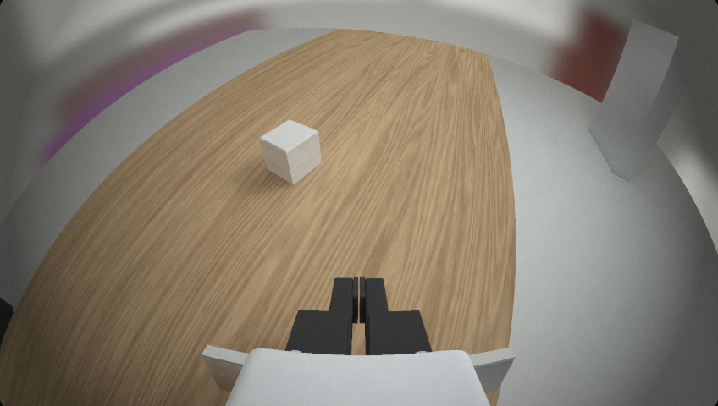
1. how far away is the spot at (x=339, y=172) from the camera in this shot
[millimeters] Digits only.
248
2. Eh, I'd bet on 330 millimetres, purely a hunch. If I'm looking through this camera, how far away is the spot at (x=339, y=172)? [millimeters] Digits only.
248
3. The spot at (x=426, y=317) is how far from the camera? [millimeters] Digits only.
157
